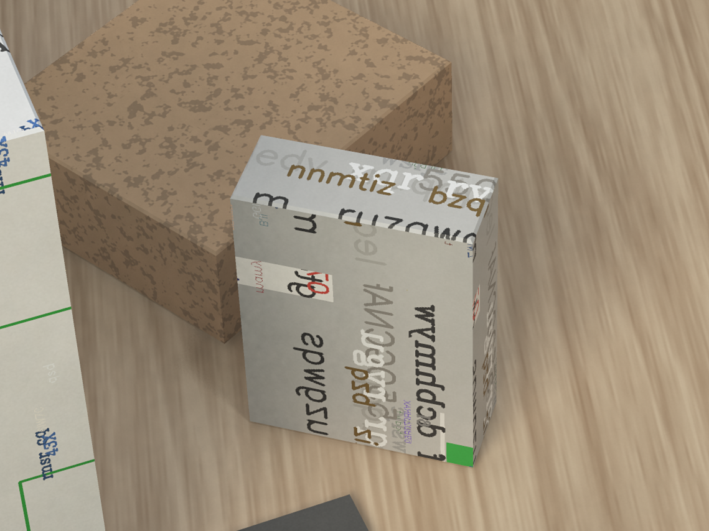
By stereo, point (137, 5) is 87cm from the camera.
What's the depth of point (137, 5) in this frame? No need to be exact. 87cm
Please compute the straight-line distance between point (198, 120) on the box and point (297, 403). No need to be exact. 10cm
